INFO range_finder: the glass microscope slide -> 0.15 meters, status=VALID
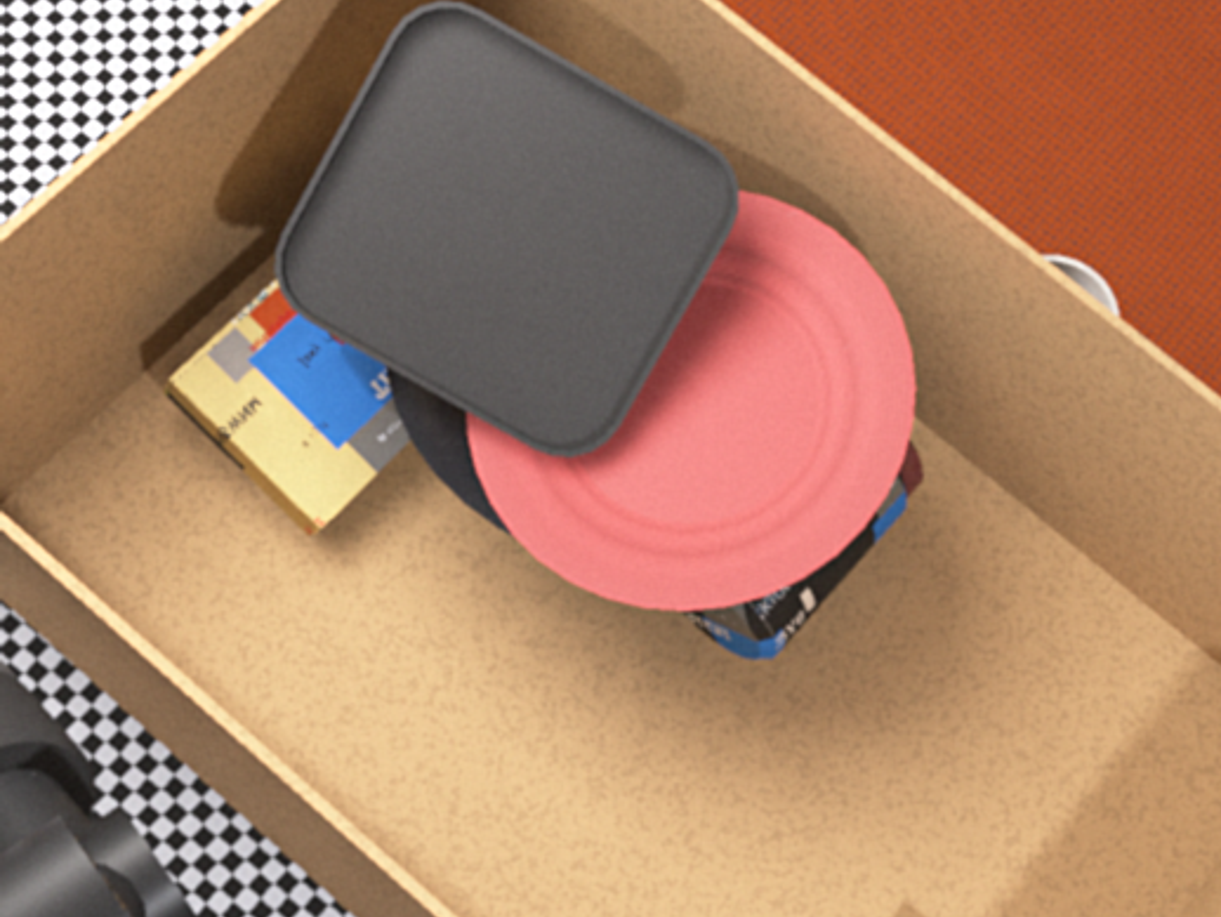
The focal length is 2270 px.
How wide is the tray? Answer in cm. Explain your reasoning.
Distance from the camera ≈ 105.6 cm
Edges: (337, 134), (676, 325)
Span in the image = √((676 - 337)² + (325 - 134)²) = 389 px
Physical span = distance from the camera · span in the image / focal length = 105.6 · 389 / 2270 = 18.1 cm
